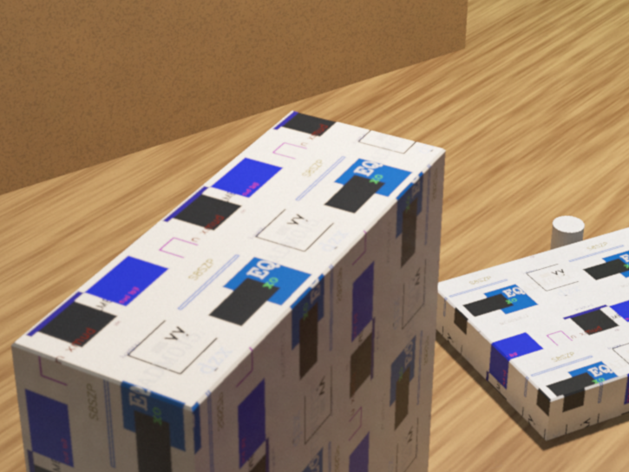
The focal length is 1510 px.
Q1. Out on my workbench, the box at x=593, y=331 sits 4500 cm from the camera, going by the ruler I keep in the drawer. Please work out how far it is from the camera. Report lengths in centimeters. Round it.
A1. That 4500 cm doesn't fit this picture. I'd estimate 72 cm.

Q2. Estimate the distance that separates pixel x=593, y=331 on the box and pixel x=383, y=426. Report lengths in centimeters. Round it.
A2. ~22 cm.

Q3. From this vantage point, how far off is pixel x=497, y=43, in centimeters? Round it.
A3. ~105 cm.

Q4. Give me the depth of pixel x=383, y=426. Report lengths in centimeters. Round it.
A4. ~53 cm.

